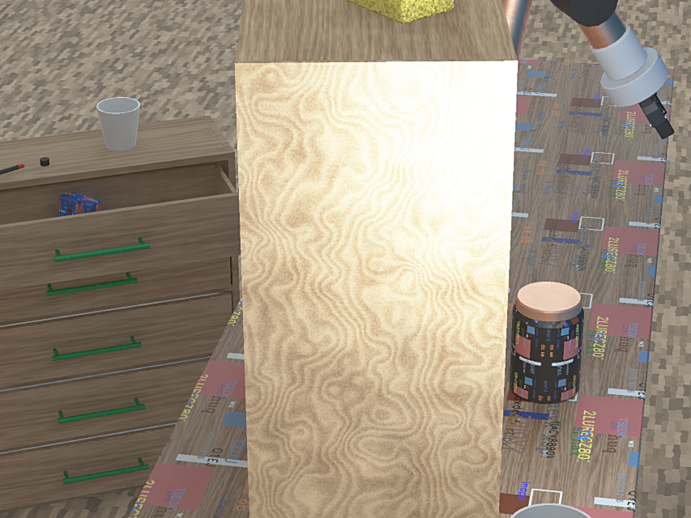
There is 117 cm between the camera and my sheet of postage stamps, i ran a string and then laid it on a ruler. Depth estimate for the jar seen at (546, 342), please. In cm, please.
216
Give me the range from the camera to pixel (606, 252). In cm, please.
256
